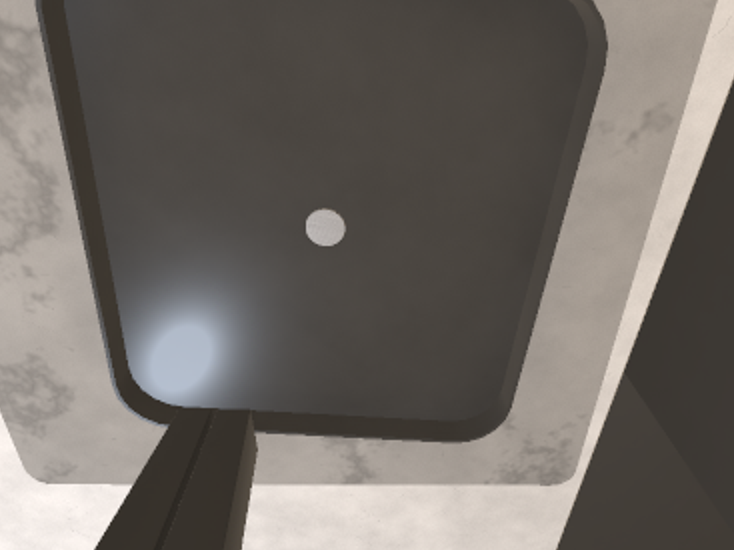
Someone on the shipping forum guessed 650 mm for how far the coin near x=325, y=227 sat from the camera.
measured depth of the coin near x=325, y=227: 284 mm
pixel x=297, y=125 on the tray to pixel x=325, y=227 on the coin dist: 55 mm
